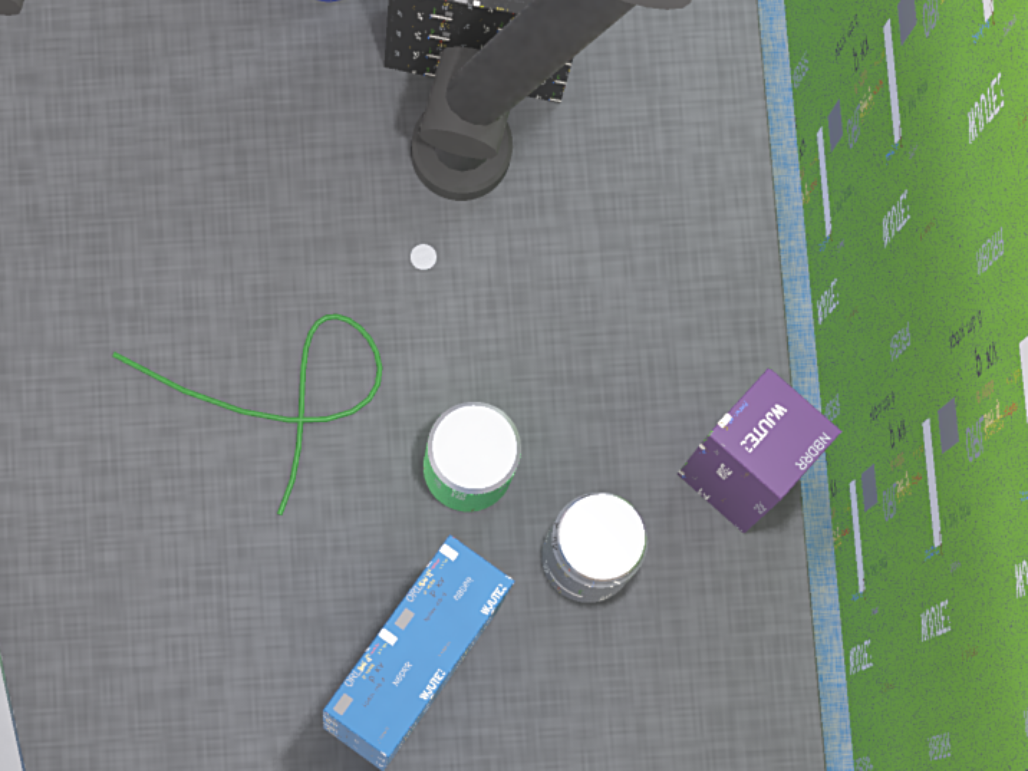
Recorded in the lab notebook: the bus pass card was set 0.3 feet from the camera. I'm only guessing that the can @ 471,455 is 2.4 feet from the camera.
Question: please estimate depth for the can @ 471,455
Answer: Approximately 7.5 feet

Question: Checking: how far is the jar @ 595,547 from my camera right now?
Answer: Approximately 7.3 feet

